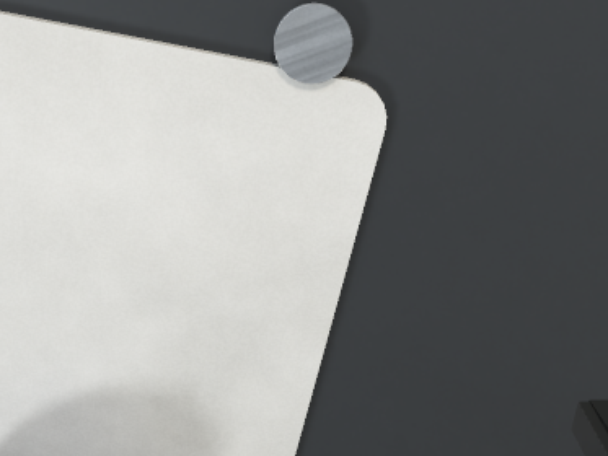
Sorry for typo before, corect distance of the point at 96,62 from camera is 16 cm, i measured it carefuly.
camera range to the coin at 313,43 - 16 cm
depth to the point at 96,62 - 16 cm
